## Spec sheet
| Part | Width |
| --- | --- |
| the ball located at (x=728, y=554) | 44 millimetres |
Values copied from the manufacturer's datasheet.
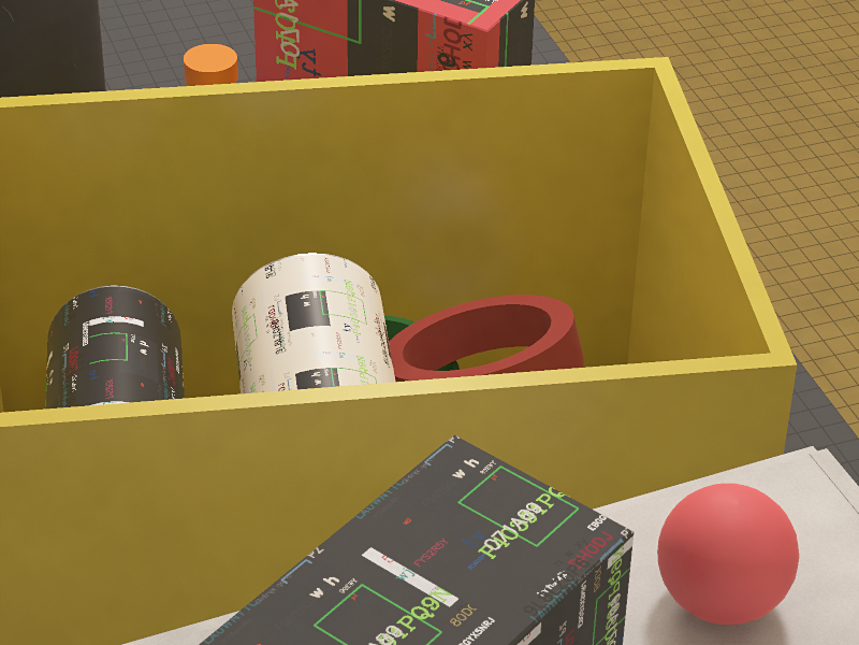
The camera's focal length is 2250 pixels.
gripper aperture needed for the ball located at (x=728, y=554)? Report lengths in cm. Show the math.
Physical size = 4.4 cm (from the question)
So the width is 4.4 cm.
